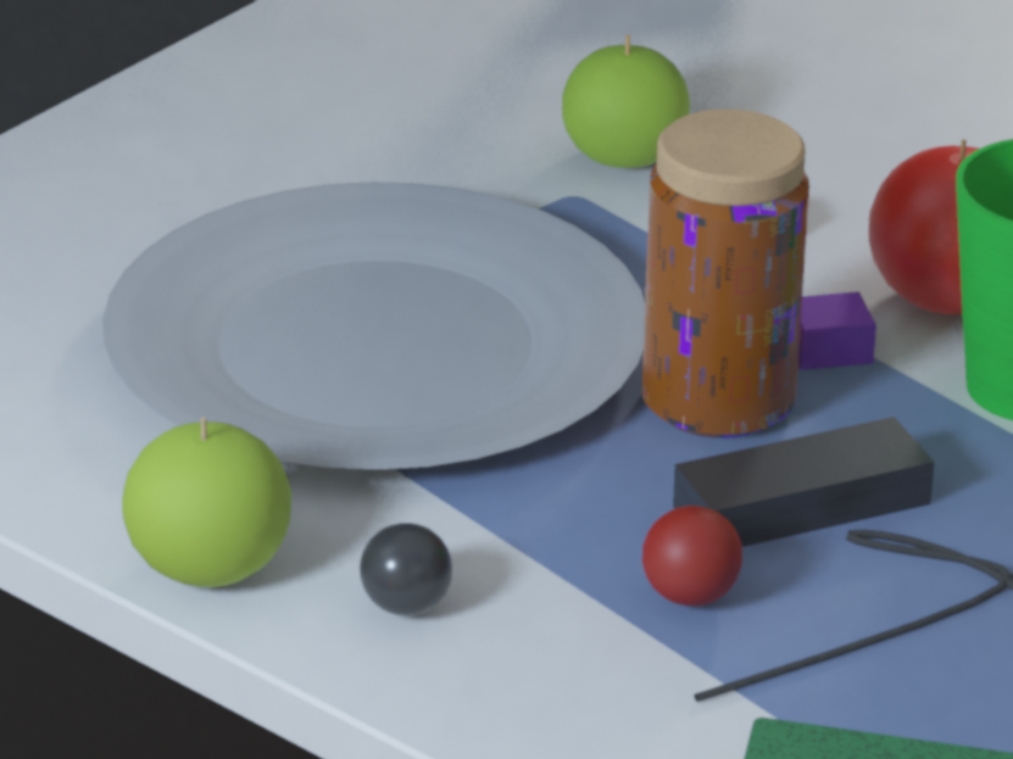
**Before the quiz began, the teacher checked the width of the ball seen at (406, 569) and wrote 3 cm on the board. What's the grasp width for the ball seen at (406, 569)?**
3 cm

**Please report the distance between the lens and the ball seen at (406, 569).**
119 cm

